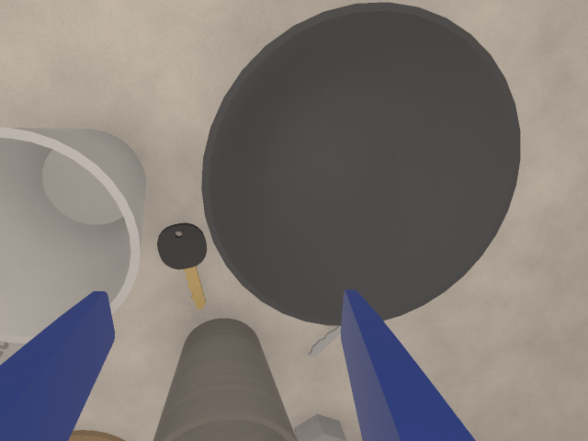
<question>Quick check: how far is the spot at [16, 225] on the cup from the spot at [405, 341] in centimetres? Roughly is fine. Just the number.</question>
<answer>23</answer>
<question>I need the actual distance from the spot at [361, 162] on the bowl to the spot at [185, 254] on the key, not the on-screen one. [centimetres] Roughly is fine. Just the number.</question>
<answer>11</answer>
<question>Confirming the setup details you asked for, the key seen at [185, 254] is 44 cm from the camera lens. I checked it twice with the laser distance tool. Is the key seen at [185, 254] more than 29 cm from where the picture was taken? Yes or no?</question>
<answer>Yes</answer>
